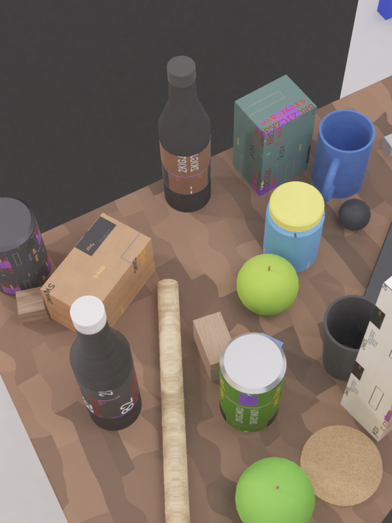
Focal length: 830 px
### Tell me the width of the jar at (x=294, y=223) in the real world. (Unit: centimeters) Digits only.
6.5

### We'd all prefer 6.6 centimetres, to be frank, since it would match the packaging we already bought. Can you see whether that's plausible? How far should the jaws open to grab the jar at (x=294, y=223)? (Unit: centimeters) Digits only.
6.5

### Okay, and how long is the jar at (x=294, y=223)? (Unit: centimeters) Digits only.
9.3

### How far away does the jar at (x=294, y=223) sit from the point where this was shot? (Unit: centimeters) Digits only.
91.6

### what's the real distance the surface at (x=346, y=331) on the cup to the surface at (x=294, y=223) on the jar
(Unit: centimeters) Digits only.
13.5

